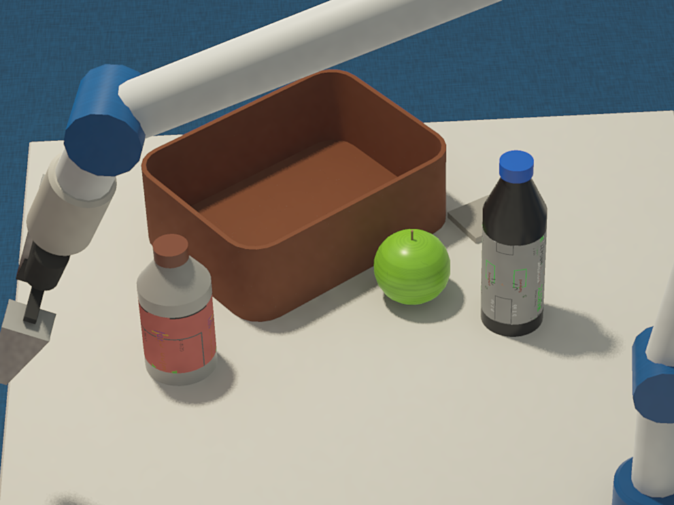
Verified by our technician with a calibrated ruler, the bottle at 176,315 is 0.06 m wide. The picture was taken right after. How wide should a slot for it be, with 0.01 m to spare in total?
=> 0.07 m.
